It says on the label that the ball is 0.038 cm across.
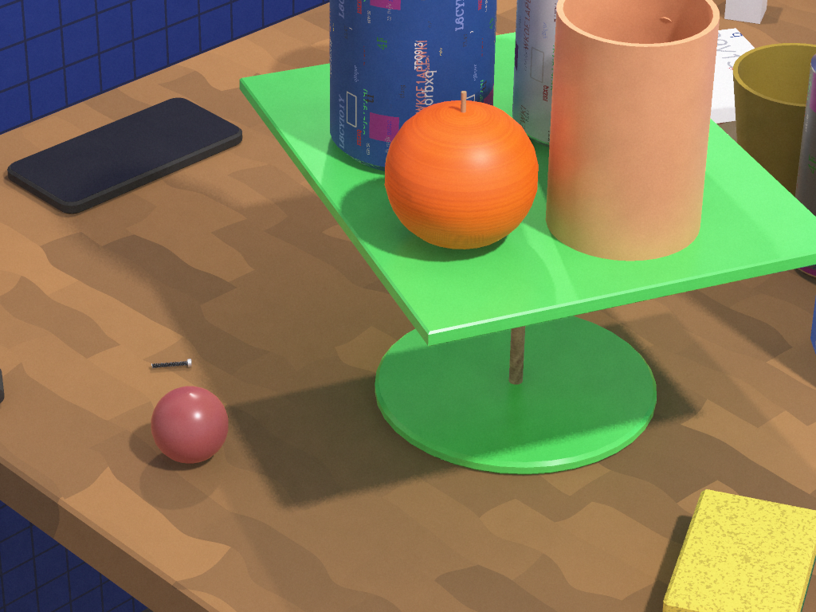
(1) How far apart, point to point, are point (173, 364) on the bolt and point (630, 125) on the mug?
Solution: 0.335 m.
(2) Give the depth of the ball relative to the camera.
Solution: 1.2 m.
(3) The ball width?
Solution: 0.038 cm can't be right. It looks like about 0.038 m.
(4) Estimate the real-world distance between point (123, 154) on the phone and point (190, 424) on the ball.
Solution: 0.33 m.
